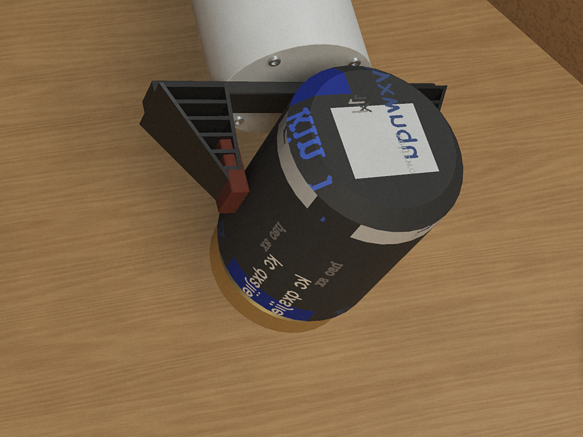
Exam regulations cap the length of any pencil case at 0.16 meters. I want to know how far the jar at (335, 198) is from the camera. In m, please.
0.377 meters or so.

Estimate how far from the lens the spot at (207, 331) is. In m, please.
0.609 meters.

